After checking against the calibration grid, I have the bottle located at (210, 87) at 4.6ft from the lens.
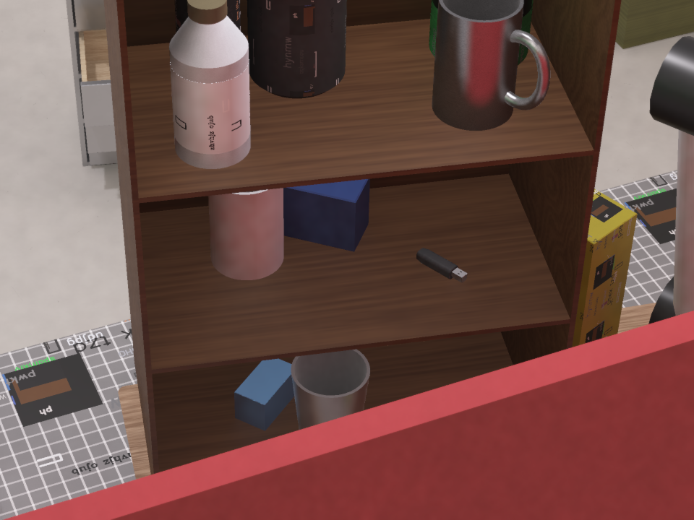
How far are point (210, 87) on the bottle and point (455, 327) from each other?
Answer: 1.1ft.
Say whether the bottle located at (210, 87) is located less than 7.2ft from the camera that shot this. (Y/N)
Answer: Y.
